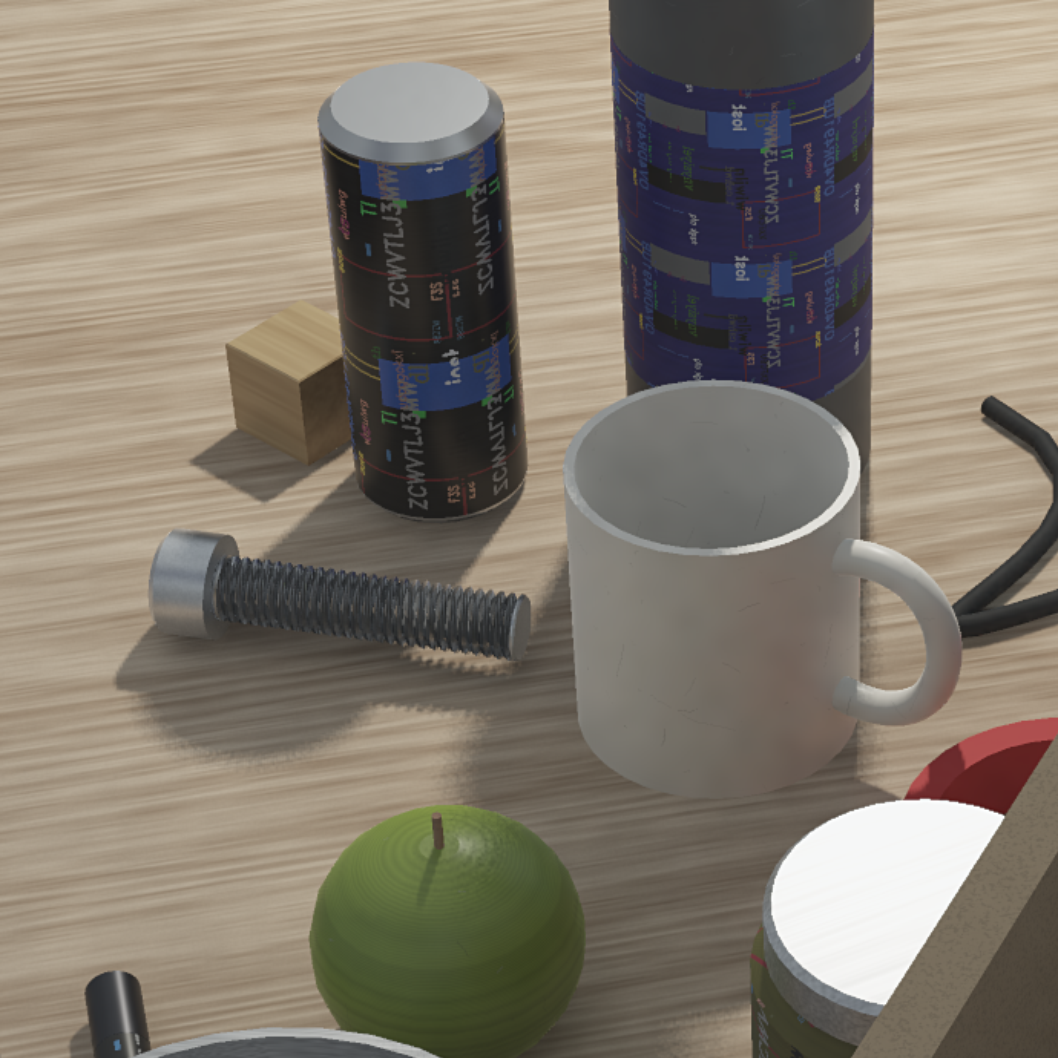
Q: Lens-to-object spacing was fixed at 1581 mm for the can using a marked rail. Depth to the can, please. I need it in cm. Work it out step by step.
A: Depth = 158.1 cm, as given
So the depth is 158.1 cm.
